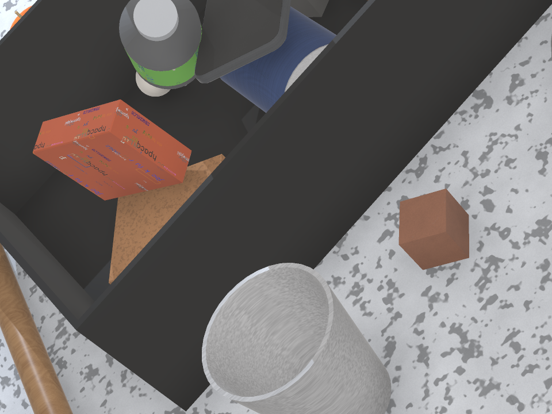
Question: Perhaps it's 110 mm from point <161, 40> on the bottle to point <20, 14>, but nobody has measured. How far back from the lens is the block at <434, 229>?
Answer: 928 mm

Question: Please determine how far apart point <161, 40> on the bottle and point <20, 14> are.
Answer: 276 mm

